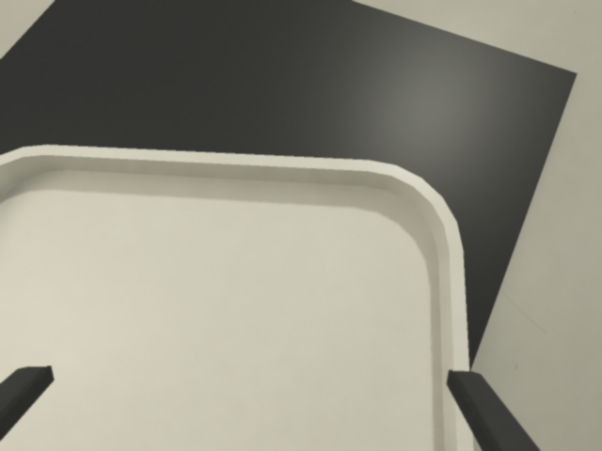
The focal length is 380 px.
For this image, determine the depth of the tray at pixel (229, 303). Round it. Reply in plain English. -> I'd estimate 19 cm.
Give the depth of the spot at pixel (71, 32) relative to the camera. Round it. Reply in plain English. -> Approximately 27 cm.
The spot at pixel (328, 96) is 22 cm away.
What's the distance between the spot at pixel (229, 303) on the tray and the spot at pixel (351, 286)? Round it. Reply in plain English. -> 6 cm
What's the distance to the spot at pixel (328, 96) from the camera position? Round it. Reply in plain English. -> The answer is 22 cm.
